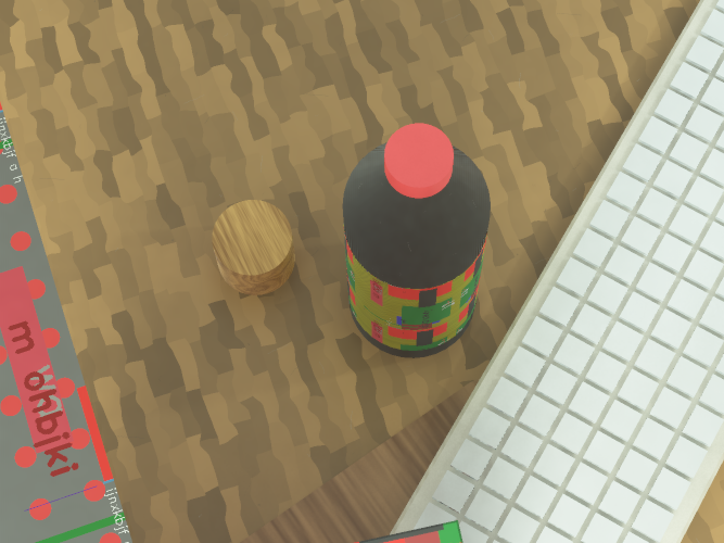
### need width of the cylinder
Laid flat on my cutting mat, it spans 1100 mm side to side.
I think there's been a mix-up: it looks like 41 mm, not 1100 mm.

